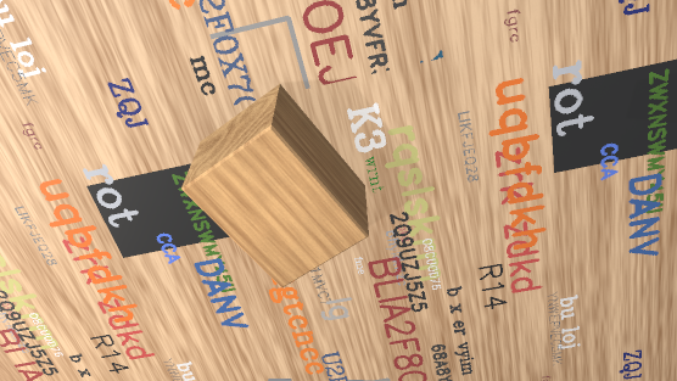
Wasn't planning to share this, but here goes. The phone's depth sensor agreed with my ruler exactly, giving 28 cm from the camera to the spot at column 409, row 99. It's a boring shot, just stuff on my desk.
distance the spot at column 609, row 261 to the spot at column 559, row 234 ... 3.4 cm
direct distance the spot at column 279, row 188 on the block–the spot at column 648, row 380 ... 26.5 cm
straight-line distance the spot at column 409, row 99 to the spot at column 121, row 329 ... 20.7 cm
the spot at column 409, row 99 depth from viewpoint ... 28 cm
